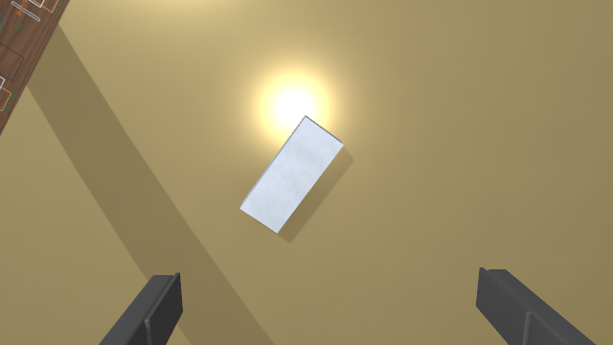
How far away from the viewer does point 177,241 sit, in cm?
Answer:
Around 39 cm.
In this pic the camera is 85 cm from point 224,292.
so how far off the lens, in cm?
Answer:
The camera is 85 cm from point 224,292.
